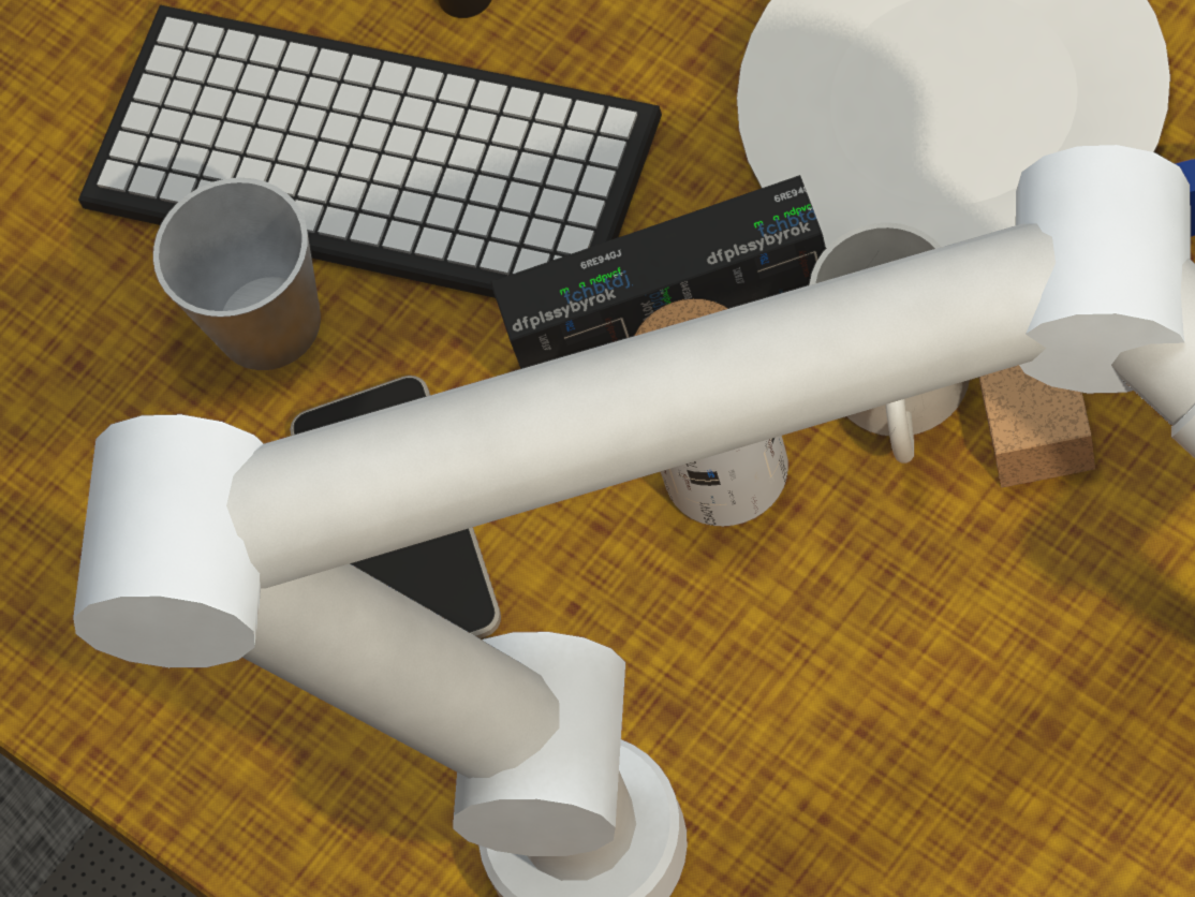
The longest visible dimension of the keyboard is 0.3 m.
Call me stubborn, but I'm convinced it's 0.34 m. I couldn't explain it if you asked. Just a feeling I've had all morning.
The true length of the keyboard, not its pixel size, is 0.3 m.
